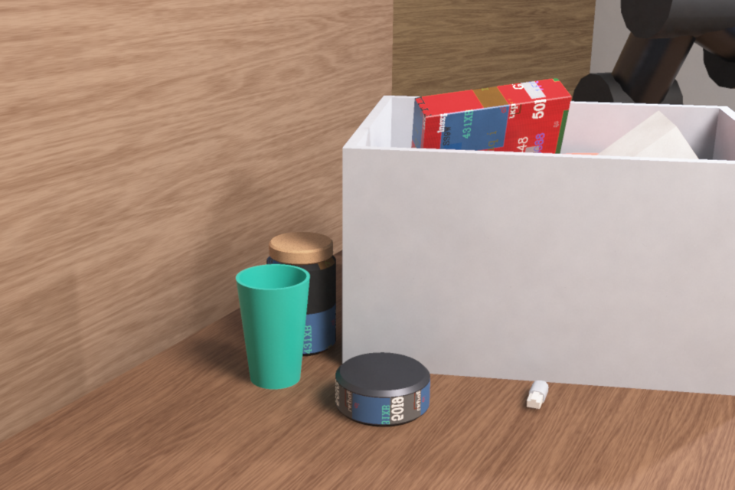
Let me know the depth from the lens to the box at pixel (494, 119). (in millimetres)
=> Roughly 932 mm.
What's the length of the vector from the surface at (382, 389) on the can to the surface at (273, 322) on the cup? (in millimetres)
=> Around 120 mm, point to point.
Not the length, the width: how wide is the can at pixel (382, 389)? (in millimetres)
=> I'd say 82 mm.
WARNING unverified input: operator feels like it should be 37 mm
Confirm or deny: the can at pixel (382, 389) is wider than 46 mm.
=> yes
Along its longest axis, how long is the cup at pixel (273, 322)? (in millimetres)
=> It comes to about 117 mm.
